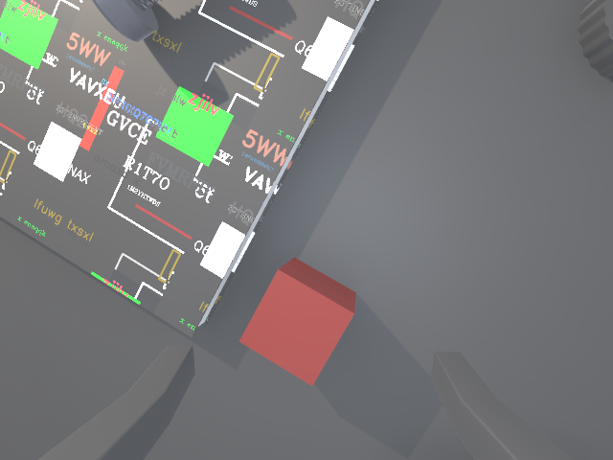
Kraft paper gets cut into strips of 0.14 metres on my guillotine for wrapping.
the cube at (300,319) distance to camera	0.135 metres
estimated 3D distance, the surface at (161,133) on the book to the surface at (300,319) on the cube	0.102 metres
